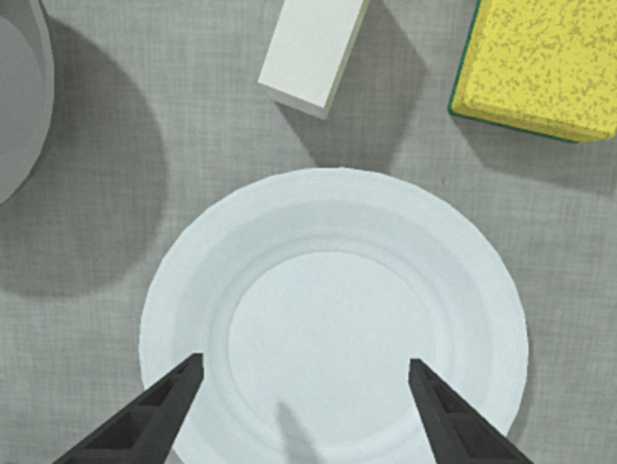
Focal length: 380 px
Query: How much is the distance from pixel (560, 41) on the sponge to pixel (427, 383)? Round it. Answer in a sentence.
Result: A straight line from pixel (560, 41) on the sponge to pixel (427, 383) would be 13 cm long.
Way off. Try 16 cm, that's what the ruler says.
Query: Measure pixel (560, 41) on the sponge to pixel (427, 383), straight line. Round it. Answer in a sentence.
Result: The straight-line distance between pixel (560, 41) on the sponge and pixel (427, 383) is 16 cm.
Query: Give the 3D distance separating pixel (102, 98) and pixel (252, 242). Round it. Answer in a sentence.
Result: The straight-line distance between pixel (102, 98) and pixel (252, 242) is 12 cm.
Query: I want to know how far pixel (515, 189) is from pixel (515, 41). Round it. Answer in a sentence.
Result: Measured in 3D, the distance from pixel (515, 189) to pixel (515, 41) is 8 cm.
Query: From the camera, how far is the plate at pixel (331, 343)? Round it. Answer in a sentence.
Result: Along the camera's viewing axis, the plate at pixel (331, 343) is 22 cm out.
